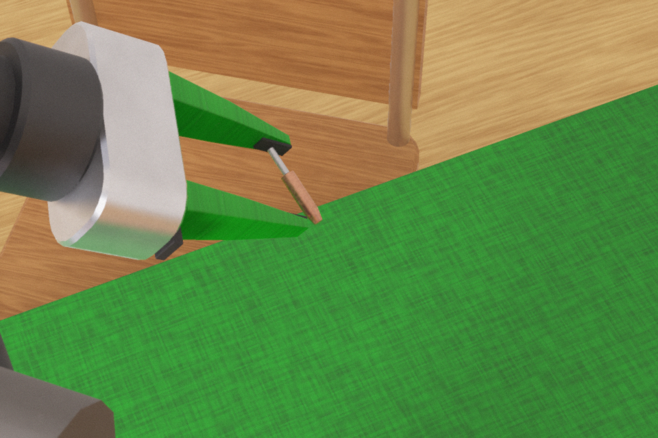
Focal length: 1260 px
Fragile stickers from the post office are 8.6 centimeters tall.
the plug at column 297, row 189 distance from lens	69.9 centimeters.
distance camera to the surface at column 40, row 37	225.5 centimeters.
